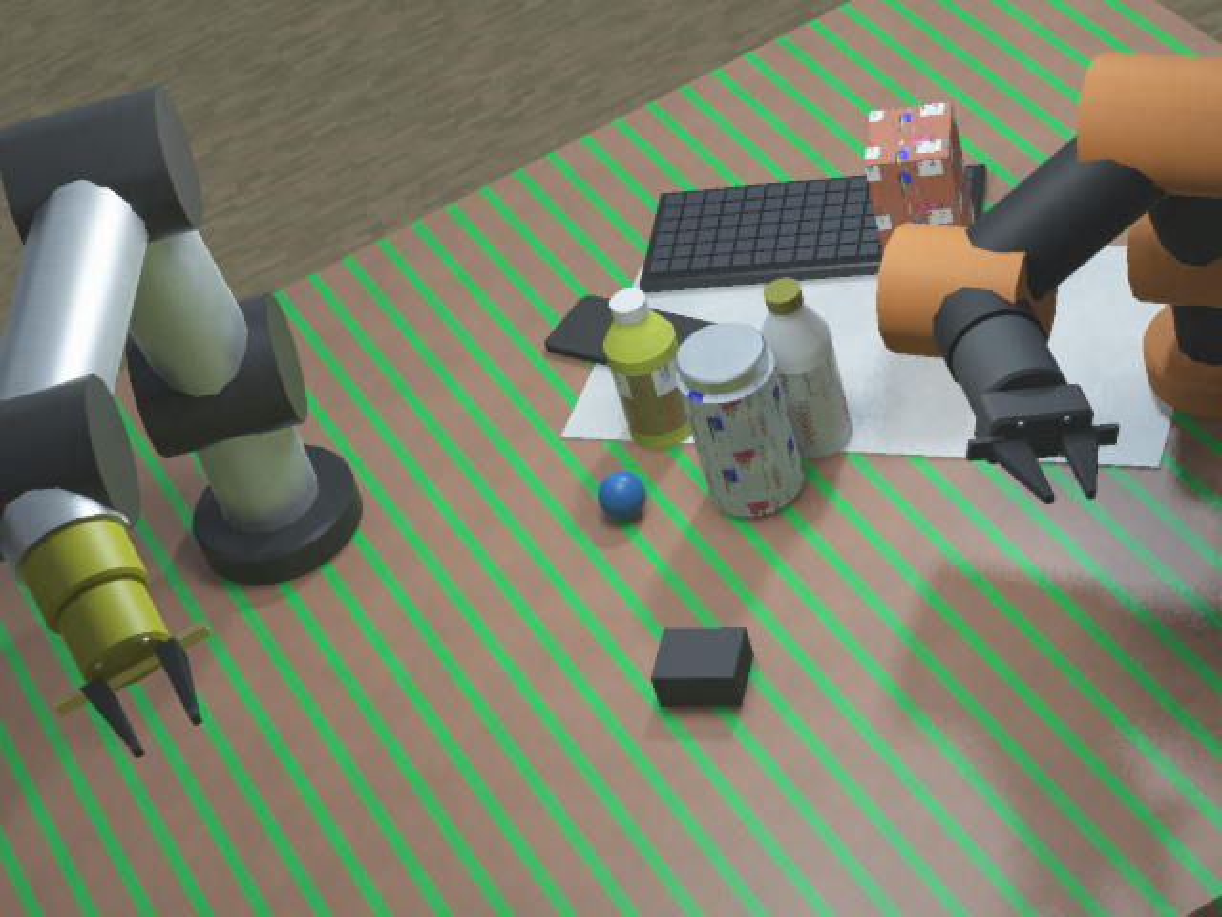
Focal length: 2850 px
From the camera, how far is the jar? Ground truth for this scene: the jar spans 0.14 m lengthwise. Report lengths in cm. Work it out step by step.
Physical size = 14.0 cm (as stated)
Edges: (713, 326), (763, 514)
Apparent size = sqrt((763 - 713)**2 + (514 - 326)**2) = 195 px
Depth = focal length * physical size / apparent size = 2850 * 14.0 / 195 = 204.6 cm
